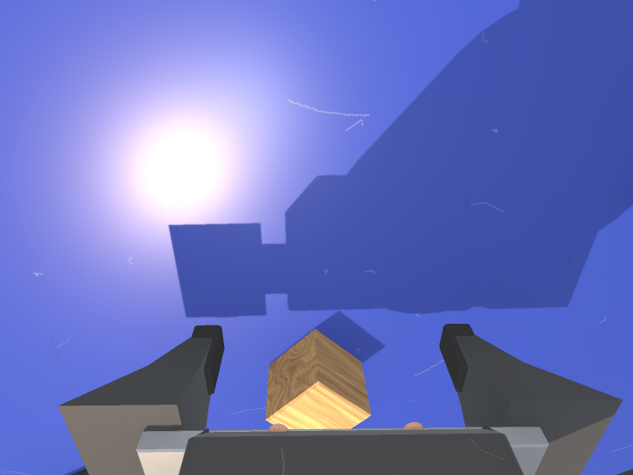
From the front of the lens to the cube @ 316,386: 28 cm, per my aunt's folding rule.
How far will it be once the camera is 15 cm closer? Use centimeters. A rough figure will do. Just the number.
13
